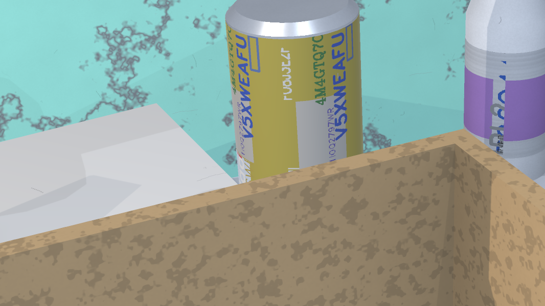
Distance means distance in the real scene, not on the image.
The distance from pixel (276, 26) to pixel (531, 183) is 0.207 meters.
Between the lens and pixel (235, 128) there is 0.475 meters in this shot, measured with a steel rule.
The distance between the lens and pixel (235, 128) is 0.475 meters.
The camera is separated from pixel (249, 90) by 0.454 meters.
